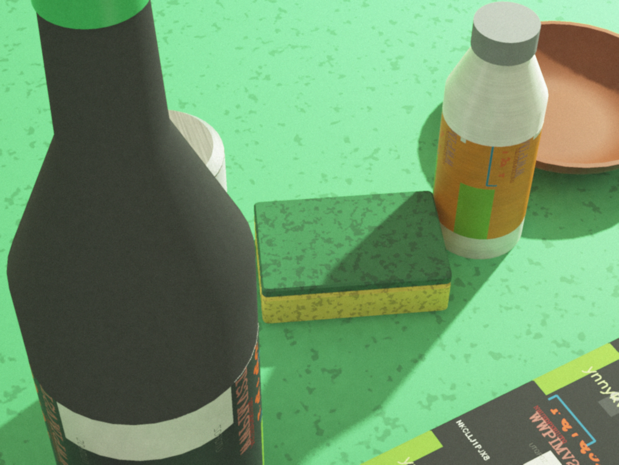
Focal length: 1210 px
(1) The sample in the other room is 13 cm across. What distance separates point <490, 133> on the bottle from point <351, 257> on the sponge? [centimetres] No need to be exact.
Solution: Approx. 9 cm
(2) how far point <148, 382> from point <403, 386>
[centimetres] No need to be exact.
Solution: Approx. 23 cm
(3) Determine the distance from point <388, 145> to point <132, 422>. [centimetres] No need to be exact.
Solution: Approx. 34 cm
